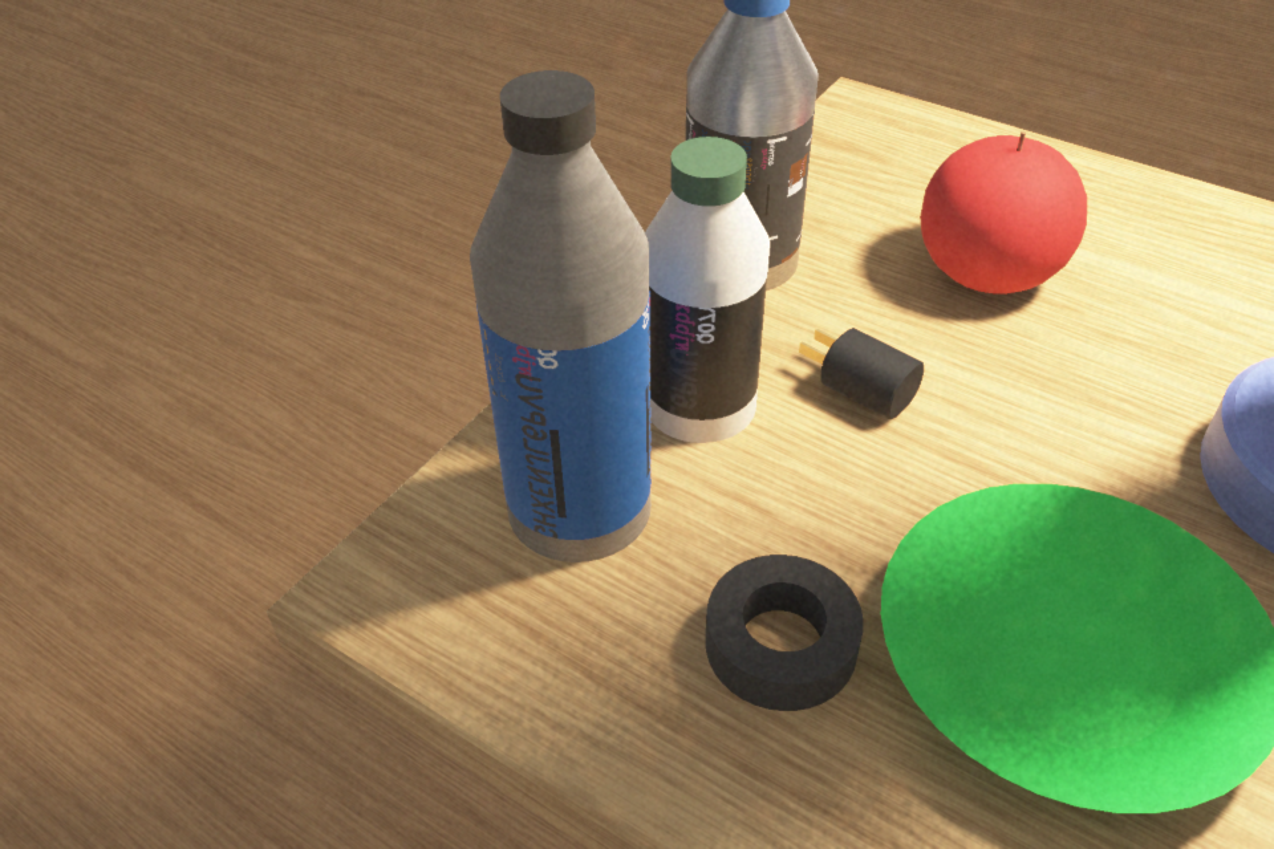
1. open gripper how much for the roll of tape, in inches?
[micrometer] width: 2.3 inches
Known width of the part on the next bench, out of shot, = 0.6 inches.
2.3
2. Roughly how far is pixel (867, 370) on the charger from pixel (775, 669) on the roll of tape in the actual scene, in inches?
6.5
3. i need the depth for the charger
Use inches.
20.6
